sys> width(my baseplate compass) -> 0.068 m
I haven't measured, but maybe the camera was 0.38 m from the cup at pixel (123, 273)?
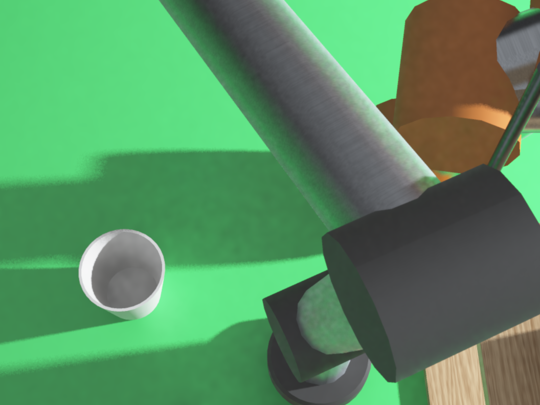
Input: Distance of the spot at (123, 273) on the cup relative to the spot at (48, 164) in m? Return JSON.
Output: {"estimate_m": 0.17}
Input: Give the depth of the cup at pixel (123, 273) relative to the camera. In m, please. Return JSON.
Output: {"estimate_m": 1.125}
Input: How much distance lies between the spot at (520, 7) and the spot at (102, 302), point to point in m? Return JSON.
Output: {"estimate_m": 0.652}
